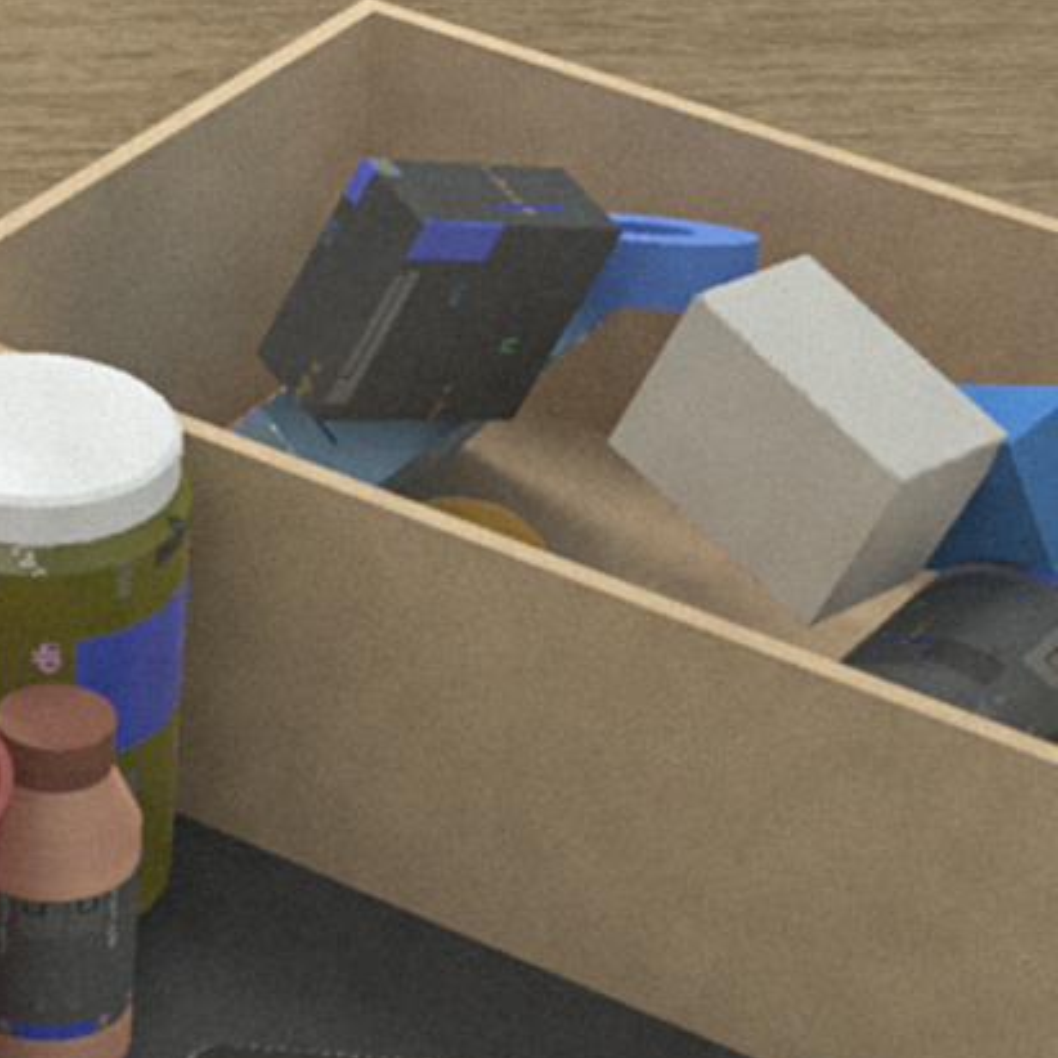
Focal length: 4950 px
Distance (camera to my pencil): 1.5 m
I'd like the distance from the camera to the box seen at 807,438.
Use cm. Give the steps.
Physical span ≈ 9.4 cm
Endpoints: (677, 325), (930, 552)
Apparent span = √((930 - 677)² + (552 - 325)²) = 340 px
Distance = focal length · physical span / apparent span = 4950 · 9.4 / 340 = 136.9 cm
